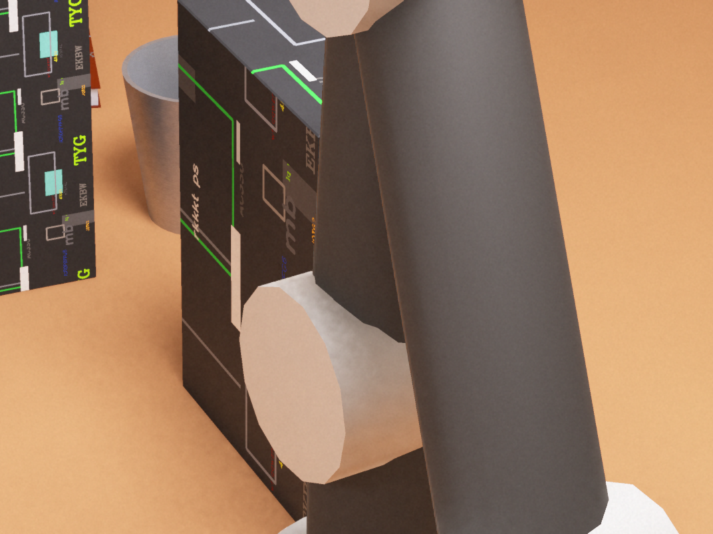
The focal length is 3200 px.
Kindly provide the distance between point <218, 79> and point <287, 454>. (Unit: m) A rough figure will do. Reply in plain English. Somewhere around 0.2m.
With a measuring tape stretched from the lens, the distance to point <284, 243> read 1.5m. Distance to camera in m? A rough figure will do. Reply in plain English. 1.5m, as you mentioned.
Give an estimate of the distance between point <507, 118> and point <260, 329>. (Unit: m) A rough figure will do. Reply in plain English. It comes to 0.2m.
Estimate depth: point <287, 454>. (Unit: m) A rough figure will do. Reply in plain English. The depth is 1.4m.
